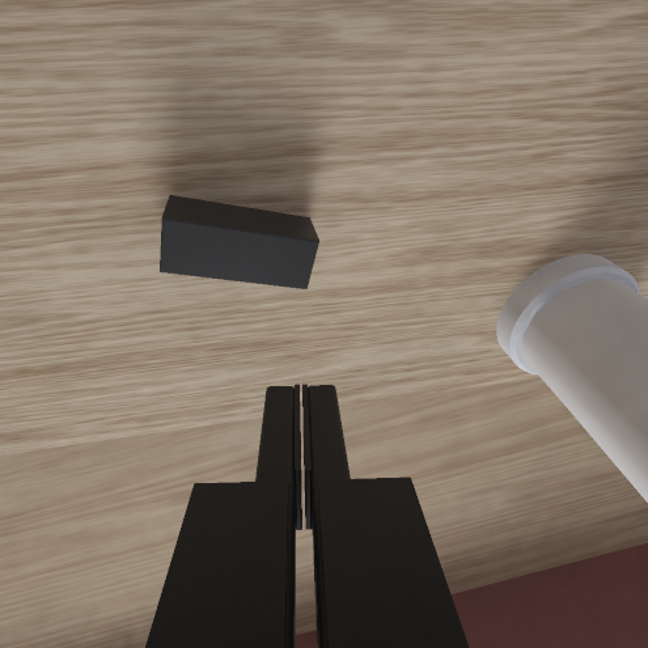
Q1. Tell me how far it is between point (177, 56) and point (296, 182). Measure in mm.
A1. About 76 millimetres

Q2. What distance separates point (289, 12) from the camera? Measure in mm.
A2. About 172 millimetres

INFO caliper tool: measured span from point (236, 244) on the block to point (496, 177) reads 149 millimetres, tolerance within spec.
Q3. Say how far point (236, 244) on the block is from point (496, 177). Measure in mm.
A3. 149 millimetres

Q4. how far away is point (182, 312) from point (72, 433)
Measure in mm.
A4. About 129 millimetres

